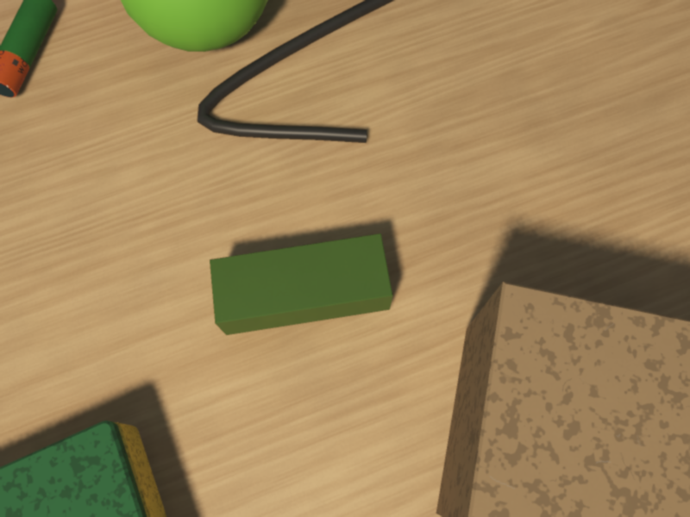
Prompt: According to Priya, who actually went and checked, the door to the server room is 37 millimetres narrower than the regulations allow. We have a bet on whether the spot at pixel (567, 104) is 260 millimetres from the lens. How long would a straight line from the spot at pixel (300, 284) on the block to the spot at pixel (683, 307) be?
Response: approximately 154 millimetres

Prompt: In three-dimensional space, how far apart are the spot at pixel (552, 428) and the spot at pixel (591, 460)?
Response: approximately 13 millimetres

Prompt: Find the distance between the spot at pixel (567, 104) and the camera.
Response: approximately 276 millimetres

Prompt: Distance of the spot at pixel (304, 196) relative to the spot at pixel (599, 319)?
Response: approximately 134 millimetres

